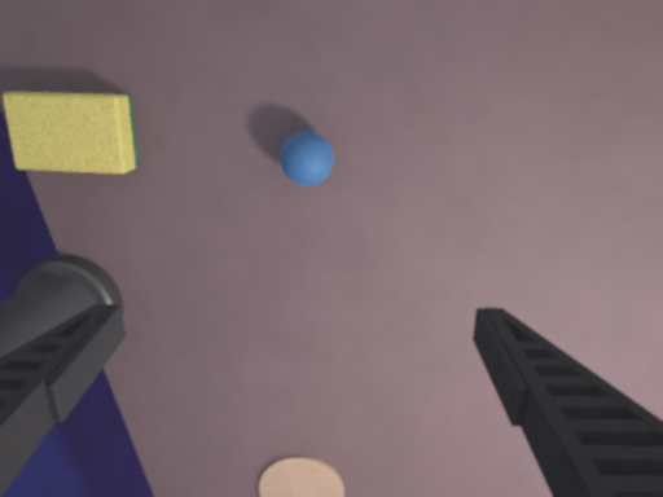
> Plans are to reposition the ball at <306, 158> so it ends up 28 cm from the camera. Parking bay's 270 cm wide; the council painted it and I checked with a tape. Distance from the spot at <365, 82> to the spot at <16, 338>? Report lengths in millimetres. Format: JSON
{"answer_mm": 304}
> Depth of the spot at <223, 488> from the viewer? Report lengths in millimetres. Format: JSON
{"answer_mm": 525}
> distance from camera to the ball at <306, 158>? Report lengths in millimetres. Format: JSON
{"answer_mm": 364}
